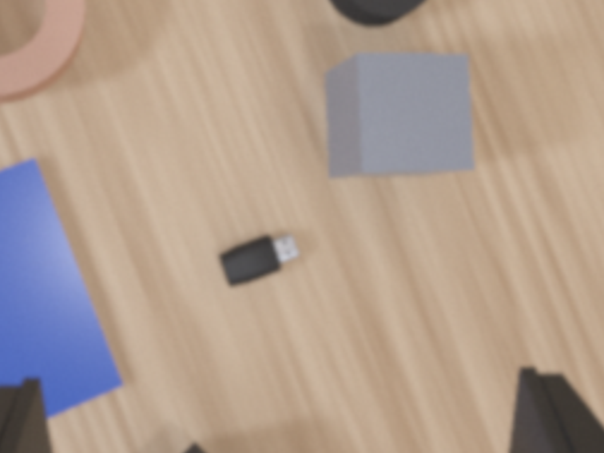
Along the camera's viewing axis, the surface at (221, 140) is 0.286m out.
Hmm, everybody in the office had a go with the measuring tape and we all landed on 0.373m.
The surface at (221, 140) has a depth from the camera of 0.373m.
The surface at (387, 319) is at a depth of 0.391m.
